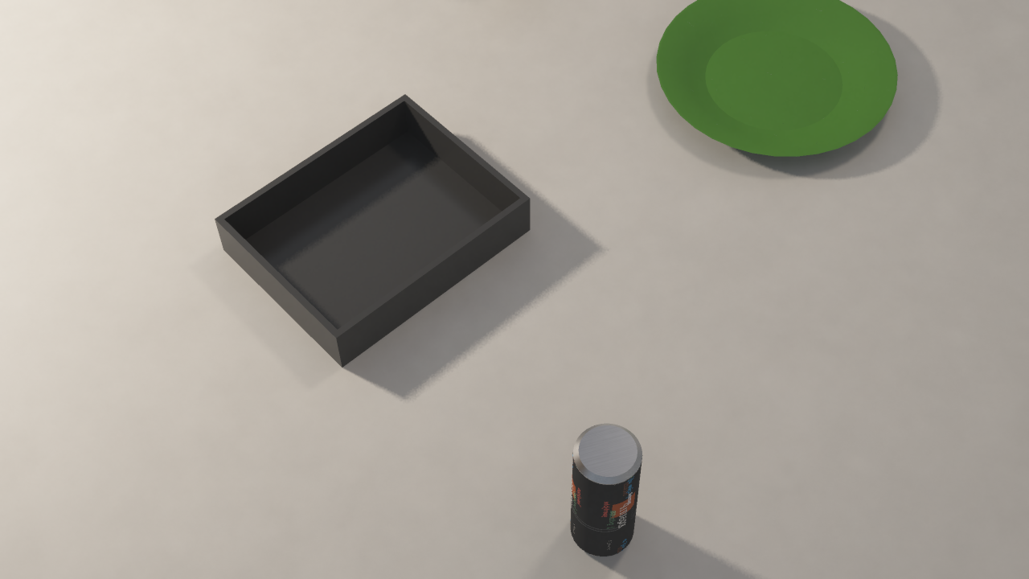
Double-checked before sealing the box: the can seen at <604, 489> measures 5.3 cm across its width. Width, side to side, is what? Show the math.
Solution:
Physical span: about 5.3 cm (given)
There's nothing to calculate: the width is 5.3 cm.
